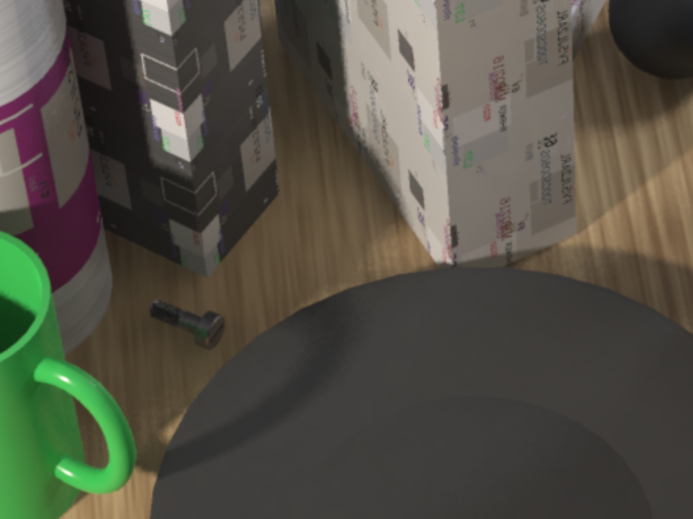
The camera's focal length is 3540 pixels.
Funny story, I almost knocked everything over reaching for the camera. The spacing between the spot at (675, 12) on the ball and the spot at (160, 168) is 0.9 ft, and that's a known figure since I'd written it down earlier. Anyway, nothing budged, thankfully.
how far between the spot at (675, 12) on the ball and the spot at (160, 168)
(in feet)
0.9 ft

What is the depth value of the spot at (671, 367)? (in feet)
5.5 ft

